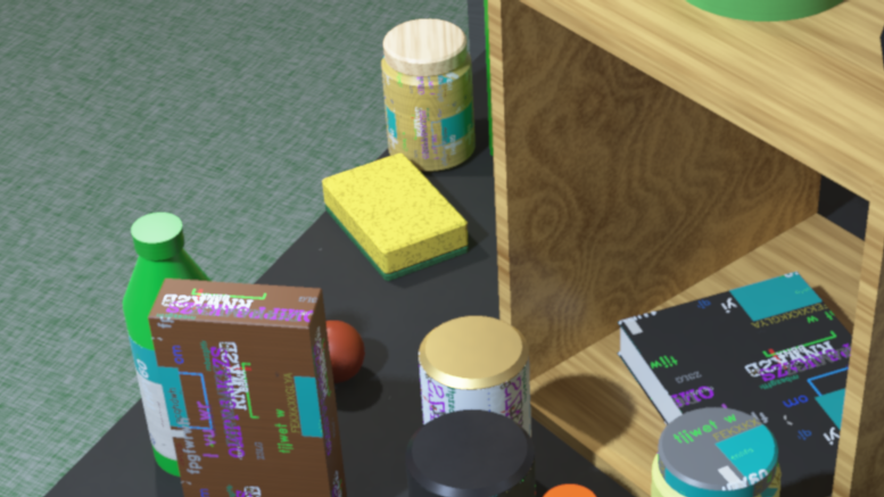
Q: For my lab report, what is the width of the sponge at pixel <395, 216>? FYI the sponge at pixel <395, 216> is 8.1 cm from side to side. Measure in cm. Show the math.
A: Real size ≈ 8.1 cm (from the question)
No estimate is needed, so the answer is 8.1 cm.
